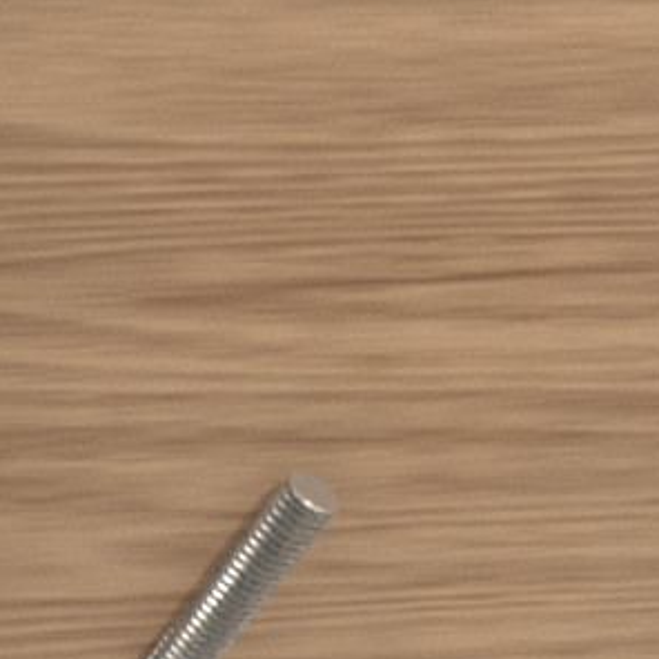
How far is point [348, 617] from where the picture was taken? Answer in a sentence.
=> The distance between the lens and point [348, 617] is 18 cm.
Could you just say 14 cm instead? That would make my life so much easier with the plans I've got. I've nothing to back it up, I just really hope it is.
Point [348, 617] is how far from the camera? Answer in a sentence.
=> The z-distance from the camera to point [348, 617] is 18 cm.
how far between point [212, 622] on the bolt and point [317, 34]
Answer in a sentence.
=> The Euclidean distance from point [212, 622] on the bolt to point [317, 34] measures 11 cm.
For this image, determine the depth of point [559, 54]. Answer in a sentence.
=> Measured from the camera, point [559, 54] is 14 cm away.
